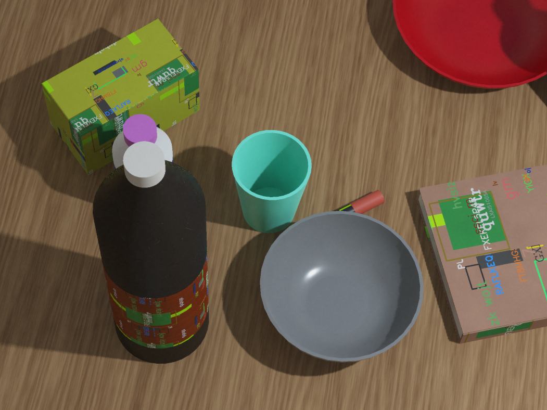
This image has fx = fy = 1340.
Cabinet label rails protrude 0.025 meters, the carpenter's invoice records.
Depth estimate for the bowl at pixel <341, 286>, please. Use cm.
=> 126.3
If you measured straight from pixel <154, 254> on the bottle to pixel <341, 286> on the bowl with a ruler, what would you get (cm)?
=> 29.3
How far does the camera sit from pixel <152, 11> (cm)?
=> 140.2
